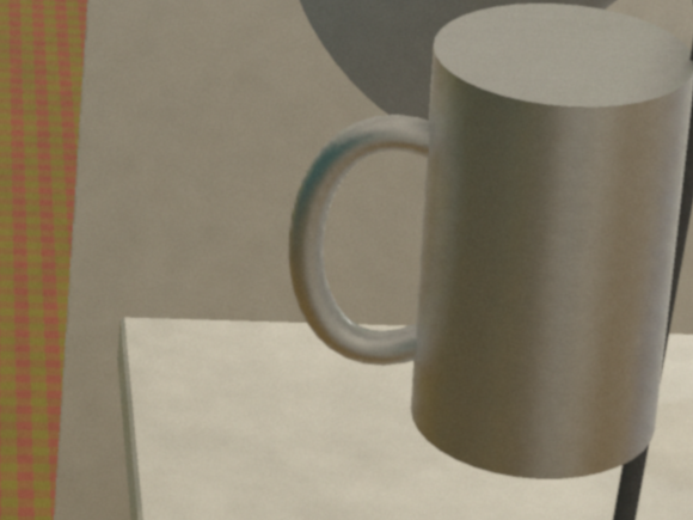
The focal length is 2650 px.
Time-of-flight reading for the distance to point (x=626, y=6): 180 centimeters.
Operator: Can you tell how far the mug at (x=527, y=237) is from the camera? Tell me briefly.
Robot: The range from the camera to the mug at (x=527, y=237) is 78.4 centimeters.
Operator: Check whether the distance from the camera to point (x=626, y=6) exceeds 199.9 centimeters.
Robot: No
